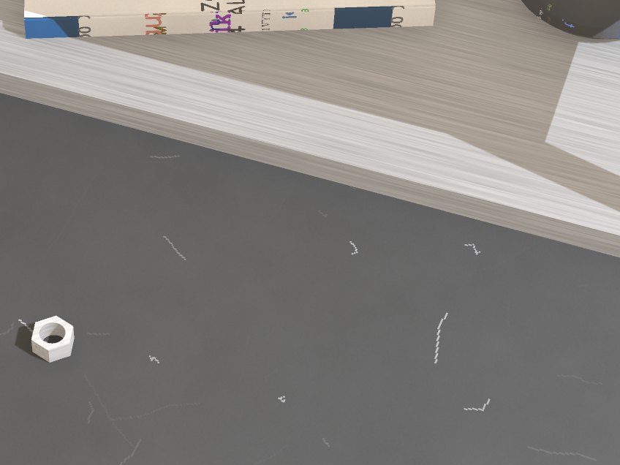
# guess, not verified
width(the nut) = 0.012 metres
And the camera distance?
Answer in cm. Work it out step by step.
Physical size ≈ 1.7 cm
Edge pixels: (32, 334), (72, 343)
Size in pixels = √((72 - 32)² + (343 - 334)²) = 41 px
Focal length ≈ 1780 px
Depth = focal length · physical size / size in pixels = 1780 · 1.7 / 41 = 73.8 cm
